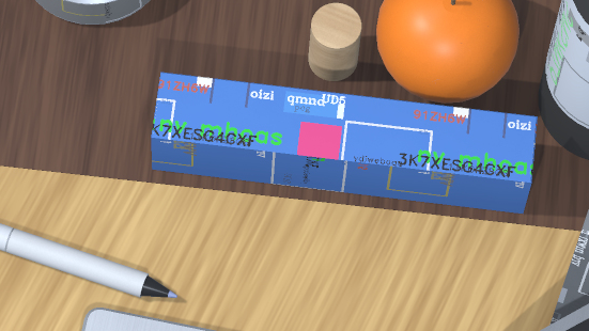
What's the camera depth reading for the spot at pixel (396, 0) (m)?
about 1.61 m

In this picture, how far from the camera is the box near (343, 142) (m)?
about 1.59 m

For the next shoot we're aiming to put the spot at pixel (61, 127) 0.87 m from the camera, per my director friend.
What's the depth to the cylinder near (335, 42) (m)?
about 1.61 m

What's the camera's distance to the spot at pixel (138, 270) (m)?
about 1.59 m

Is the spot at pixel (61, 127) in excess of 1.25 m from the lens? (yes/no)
yes

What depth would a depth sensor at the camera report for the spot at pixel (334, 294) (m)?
about 1.6 m

